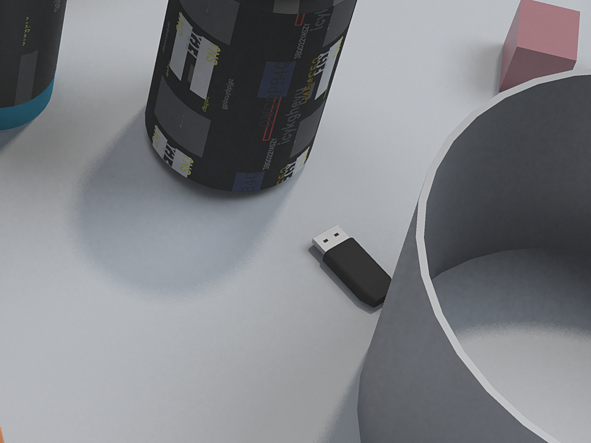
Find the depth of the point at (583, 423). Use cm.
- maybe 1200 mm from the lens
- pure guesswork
I'd estimate 88.3cm.
